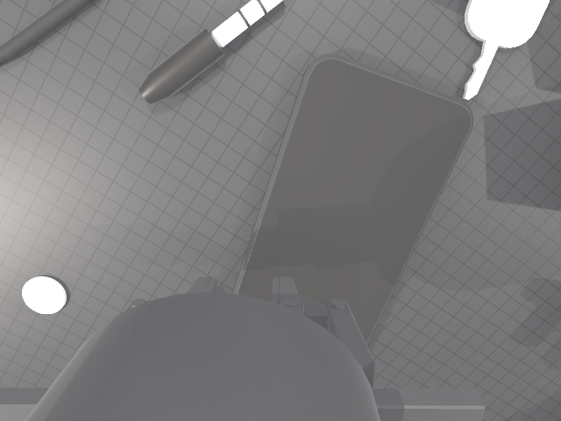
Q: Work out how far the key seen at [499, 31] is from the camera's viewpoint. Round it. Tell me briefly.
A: The depth at the key seen at [499, 31] is 0.14 m.
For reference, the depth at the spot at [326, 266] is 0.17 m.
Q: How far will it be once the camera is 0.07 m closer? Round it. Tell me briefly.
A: That would be 0.1 m.
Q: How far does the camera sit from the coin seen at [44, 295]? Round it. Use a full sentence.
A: The coin seen at [44, 295] is at a depth of 0.18 m.
